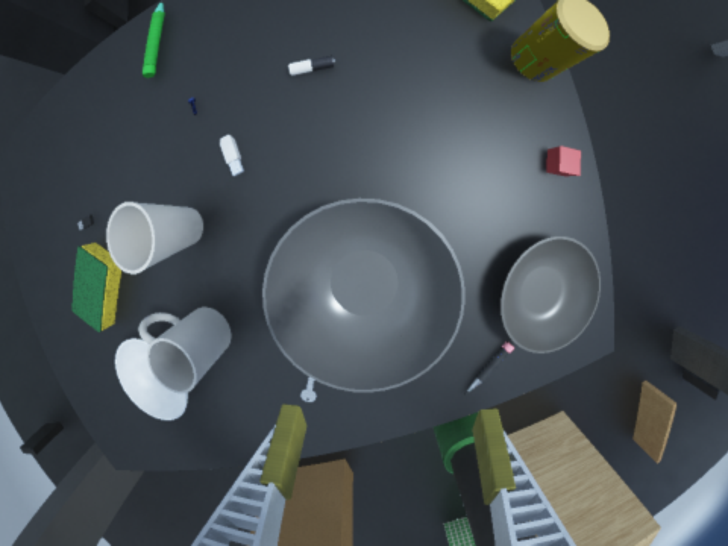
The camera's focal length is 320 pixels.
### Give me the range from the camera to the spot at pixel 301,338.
about 335 millimeters

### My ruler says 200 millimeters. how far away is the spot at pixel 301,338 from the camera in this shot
200 millimeters

